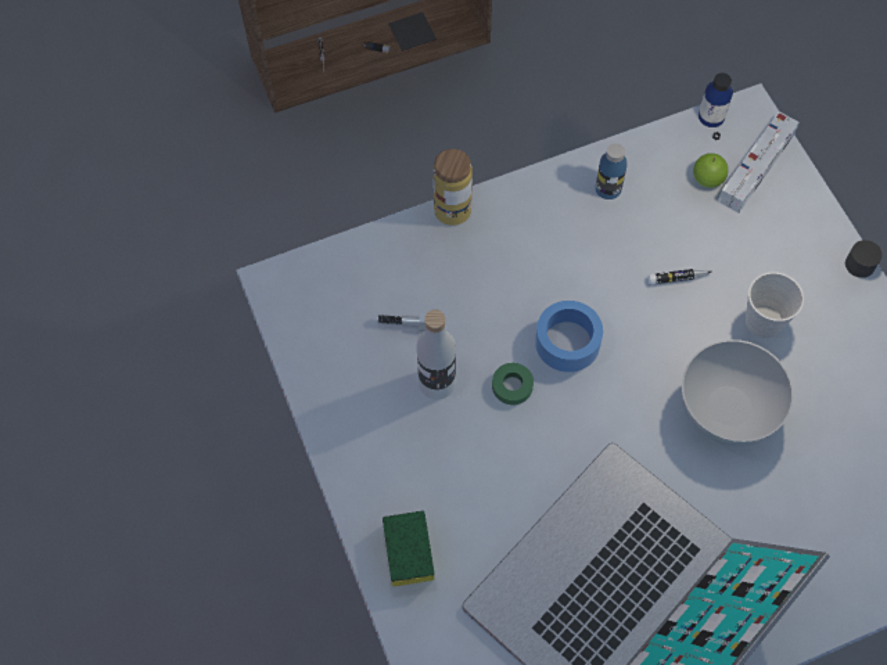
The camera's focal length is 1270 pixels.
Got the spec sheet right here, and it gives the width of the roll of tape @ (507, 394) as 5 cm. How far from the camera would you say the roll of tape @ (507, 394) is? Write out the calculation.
True size = 5.0 cm, as given
Edges: (492, 383), (532, 383)
Size in pixels = 532 − 492 = 40 px
Distance from the camera = focal length × true size / size in pixels = 1270 × 5.0 / 40 = 158.8 cm
